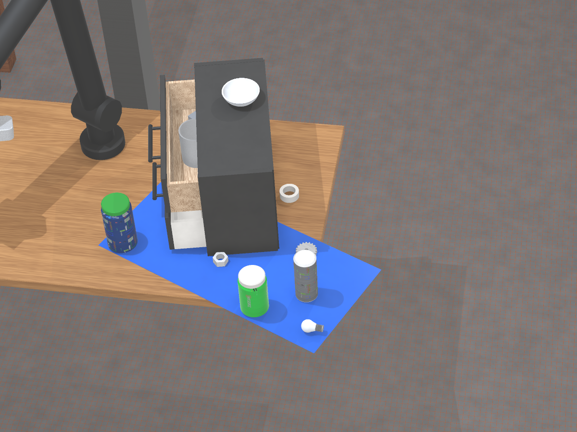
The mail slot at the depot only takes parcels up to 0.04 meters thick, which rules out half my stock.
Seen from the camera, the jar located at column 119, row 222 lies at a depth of 3.43 meters.
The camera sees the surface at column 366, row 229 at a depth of 4.61 meters.
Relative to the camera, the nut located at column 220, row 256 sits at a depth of 3.49 meters.
